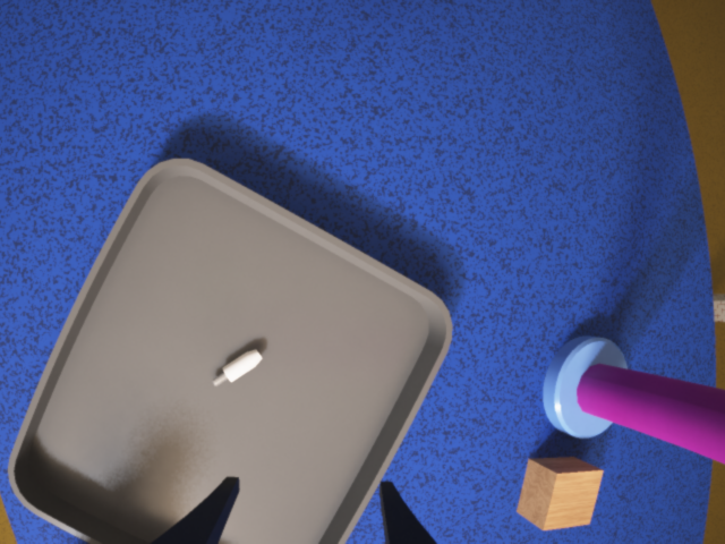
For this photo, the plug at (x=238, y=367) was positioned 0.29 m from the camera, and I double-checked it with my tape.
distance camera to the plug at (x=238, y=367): 0.29 m.
